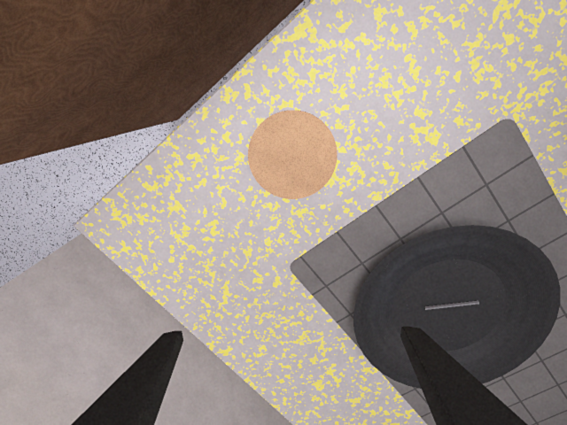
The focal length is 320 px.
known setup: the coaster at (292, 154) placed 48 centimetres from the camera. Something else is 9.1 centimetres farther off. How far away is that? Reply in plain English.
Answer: Going by the figure you gave, it's 57.1 centimetres.
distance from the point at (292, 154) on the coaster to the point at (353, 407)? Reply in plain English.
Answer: The 3D distance between the point at (292, 154) on the coaster and the point at (353, 407) comes to 53.6 centimetres.
